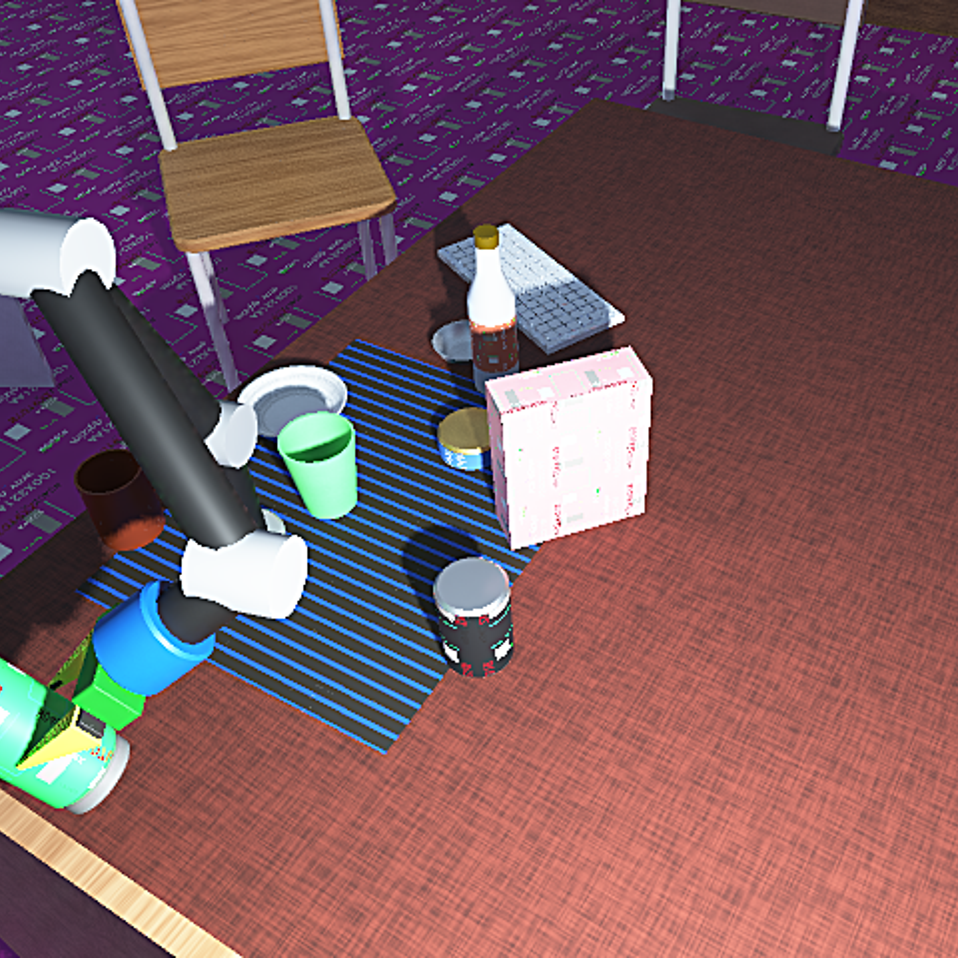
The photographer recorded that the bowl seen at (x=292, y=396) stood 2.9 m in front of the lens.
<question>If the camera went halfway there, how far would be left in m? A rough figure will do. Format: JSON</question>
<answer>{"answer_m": 1.45}</answer>
